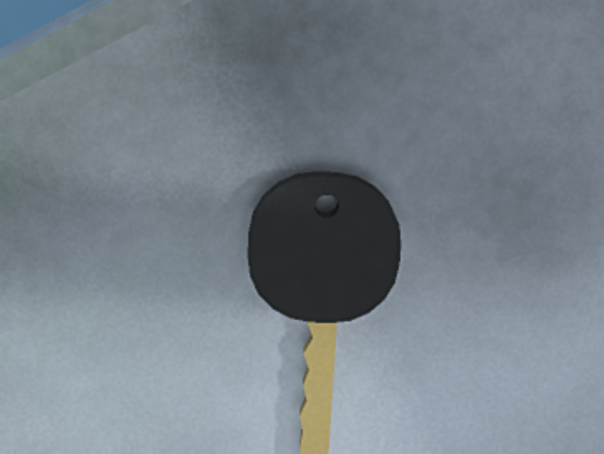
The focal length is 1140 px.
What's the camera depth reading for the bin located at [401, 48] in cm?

About 18.9 cm

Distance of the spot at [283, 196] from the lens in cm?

About 19.1 cm

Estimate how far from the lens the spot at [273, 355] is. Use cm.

About 20.3 cm

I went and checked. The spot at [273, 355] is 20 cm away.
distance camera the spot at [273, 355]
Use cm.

20 cm

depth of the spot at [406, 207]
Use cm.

About 19.3 cm

